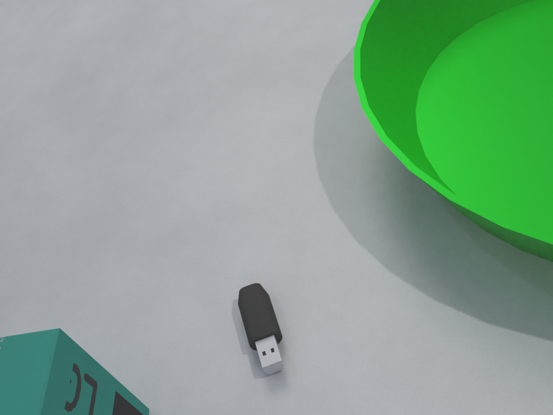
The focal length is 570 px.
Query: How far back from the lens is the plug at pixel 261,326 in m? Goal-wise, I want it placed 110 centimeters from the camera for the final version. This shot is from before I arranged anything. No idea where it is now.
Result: Roughly 0.231 m.
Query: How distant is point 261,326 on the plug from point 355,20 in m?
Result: Roughly 0.221 m.
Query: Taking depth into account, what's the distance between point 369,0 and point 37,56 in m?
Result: Roughly 0.245 m.
